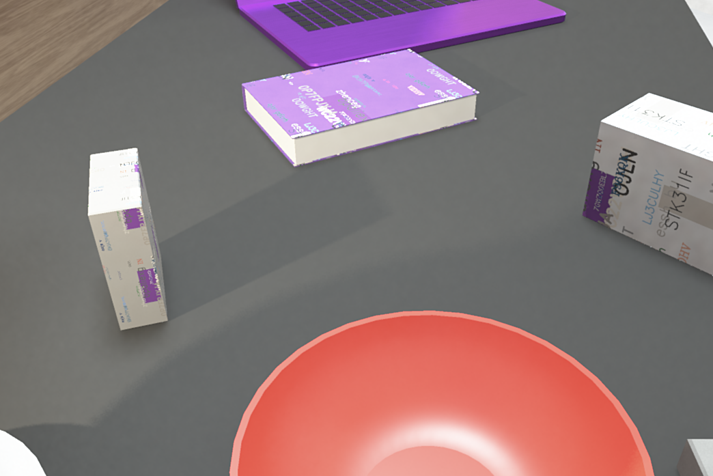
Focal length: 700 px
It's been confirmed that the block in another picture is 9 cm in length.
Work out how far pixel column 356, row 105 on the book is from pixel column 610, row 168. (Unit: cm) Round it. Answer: Around 23 cm
